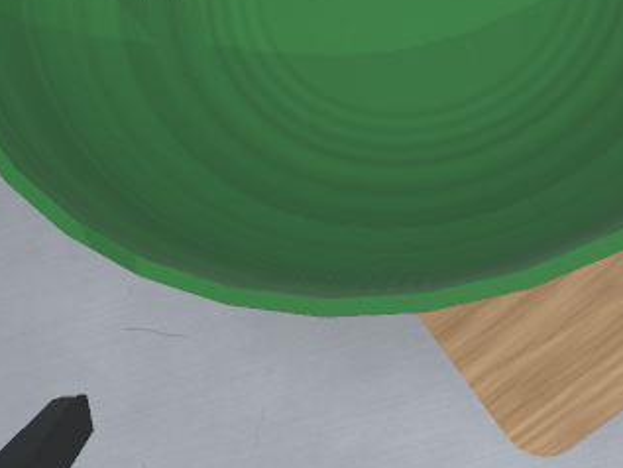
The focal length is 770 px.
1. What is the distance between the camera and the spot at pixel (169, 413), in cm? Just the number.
19
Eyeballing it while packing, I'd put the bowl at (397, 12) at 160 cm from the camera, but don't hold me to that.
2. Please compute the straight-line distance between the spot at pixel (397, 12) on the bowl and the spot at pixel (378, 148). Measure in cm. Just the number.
4
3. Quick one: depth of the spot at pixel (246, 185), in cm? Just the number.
18
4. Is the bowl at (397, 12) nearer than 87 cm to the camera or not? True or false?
true
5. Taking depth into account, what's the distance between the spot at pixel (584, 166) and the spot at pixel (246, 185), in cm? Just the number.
7
